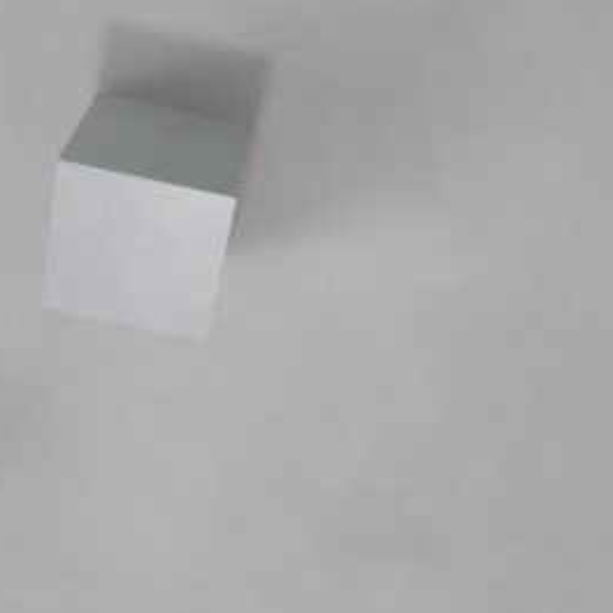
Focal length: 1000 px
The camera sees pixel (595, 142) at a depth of 20.9cm.
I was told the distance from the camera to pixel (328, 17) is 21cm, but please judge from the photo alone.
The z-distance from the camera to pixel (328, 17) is 19.7cm.
